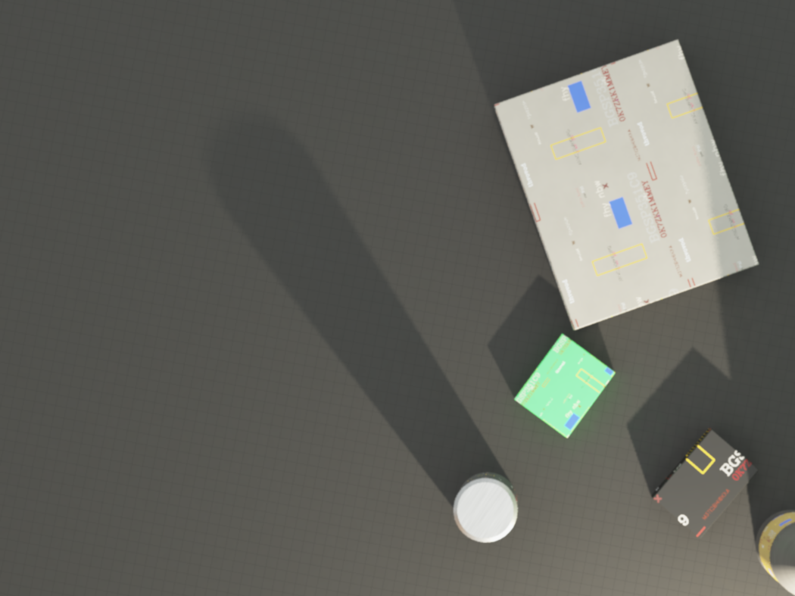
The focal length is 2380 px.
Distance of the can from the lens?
246 centimetres
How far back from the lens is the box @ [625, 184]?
252 centimetres
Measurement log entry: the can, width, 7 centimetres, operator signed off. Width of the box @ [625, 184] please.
22 centimetres
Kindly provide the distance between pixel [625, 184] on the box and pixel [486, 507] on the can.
40 centimetres
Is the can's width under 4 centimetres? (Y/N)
N
